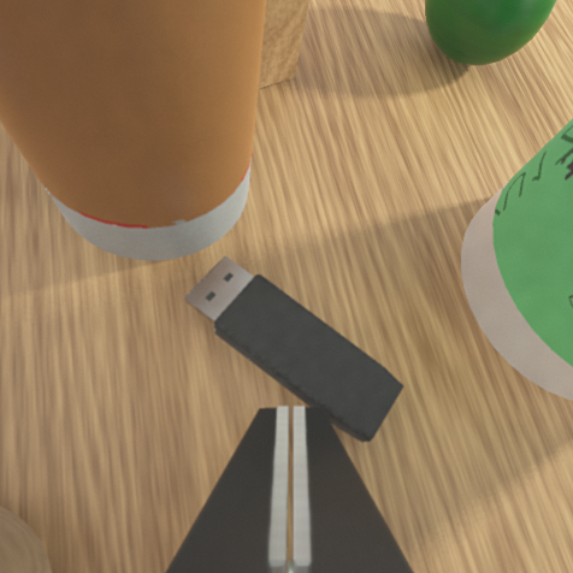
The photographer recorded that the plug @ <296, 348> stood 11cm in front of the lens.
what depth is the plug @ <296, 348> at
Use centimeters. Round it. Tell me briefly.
Based on your figure, 11cm.

